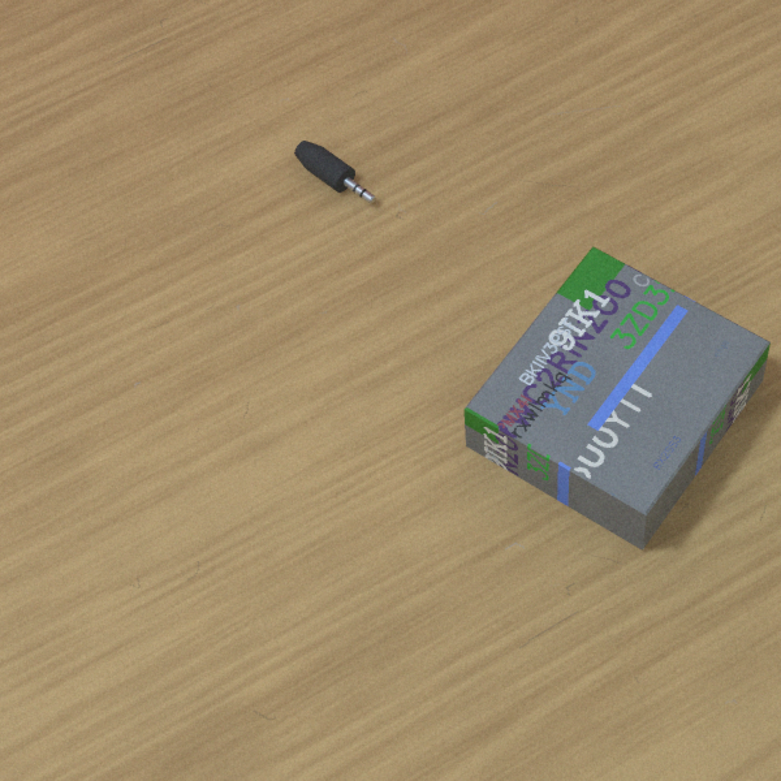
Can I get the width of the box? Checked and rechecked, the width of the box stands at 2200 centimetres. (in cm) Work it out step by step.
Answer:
2200 centimetres can't be right, so I'll go by the picture.
Depth ≈ 65.4 cm
Opposite edges: (528, 330), (707, 457)
Apparent span = √((707 − 528)² + (457 − 330)²) = 219 px
Focal length ≈ 1960 px
Actual span = depth × apparent span / focal length = 65.4 × 219 / 1960 = 7.3 cm
